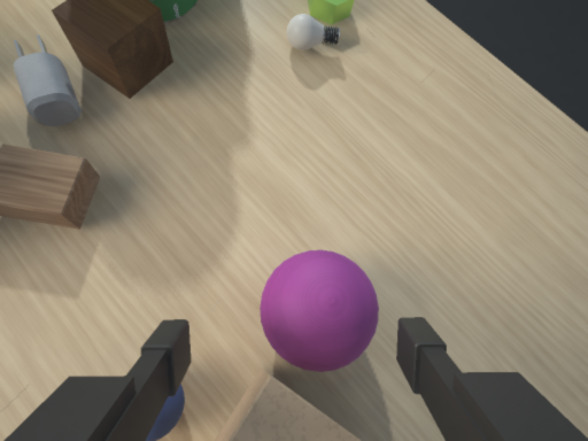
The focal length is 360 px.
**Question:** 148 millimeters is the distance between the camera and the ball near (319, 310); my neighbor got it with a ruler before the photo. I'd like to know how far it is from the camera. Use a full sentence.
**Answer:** The ball near (319, 310) sits 148 millimeters from the camera.

